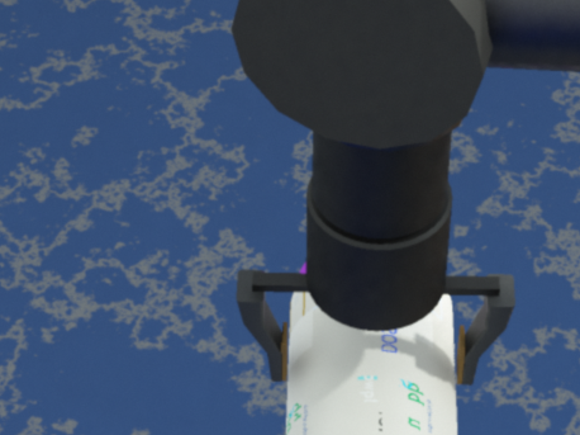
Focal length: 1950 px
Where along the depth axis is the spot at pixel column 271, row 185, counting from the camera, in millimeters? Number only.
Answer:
2391
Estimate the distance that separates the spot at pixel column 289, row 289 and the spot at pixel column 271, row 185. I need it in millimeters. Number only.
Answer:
1427
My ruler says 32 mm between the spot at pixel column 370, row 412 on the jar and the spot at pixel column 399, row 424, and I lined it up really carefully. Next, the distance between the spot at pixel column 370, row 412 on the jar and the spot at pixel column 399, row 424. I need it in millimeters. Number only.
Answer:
32
